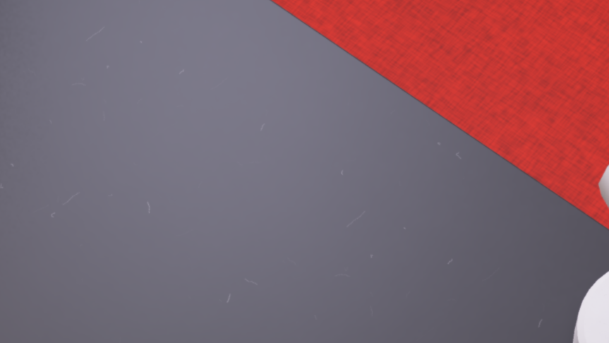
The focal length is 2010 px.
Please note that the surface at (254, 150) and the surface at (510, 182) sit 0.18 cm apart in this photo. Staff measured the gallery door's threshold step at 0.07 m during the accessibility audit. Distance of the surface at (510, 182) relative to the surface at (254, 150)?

It looks closer to 0.18 m, so I'd double-check that 0.18 cm.

